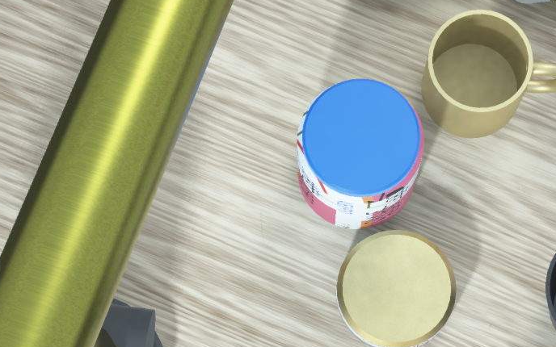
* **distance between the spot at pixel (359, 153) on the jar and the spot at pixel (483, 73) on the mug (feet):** 0.6
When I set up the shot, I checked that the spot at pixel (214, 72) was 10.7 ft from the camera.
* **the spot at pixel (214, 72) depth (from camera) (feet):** 10.7
